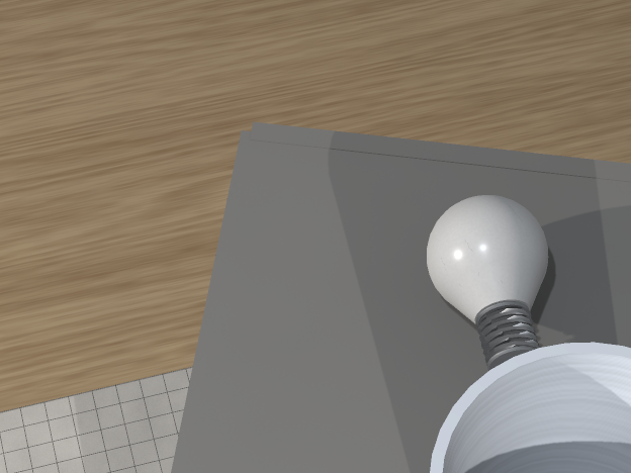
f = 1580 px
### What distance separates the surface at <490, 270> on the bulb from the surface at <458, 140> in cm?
about 170.4 cm

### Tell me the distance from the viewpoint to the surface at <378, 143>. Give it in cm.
about 53.5 cm

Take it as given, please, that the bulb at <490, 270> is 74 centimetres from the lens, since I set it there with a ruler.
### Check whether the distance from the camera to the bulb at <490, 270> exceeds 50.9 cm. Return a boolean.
true

